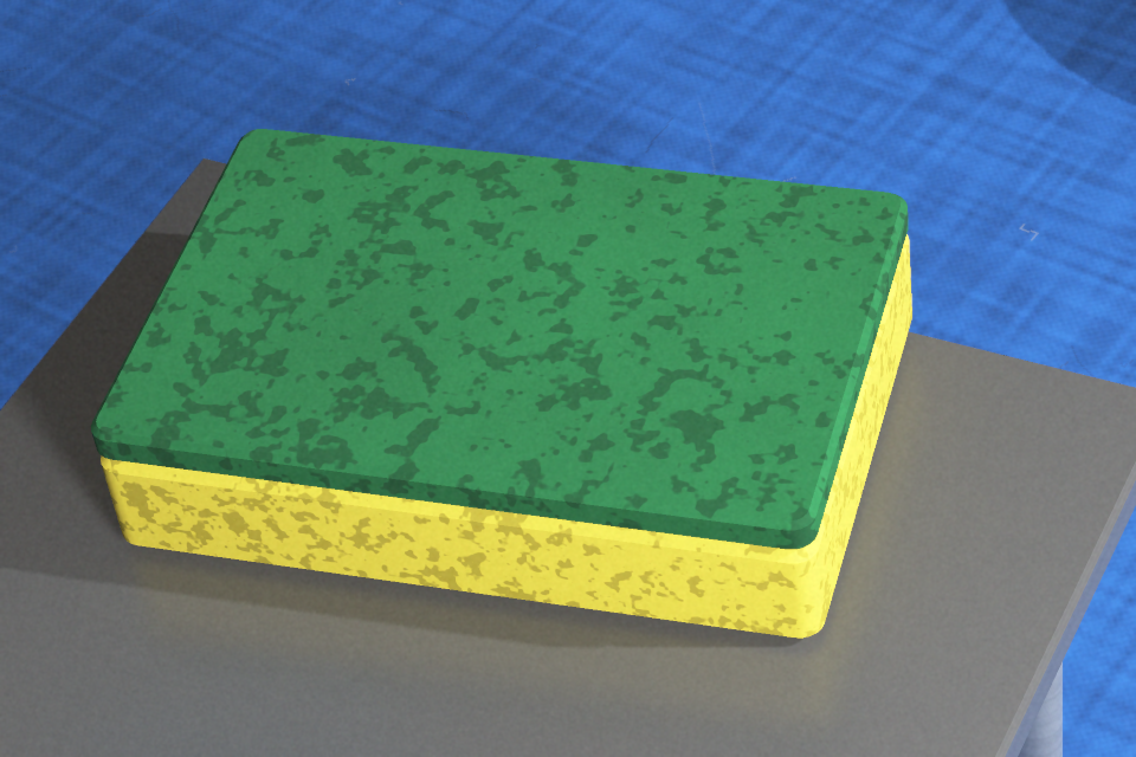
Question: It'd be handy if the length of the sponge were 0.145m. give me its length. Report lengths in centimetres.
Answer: 11.5 centimetres

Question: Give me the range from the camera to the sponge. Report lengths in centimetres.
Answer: 47.6 centimetres

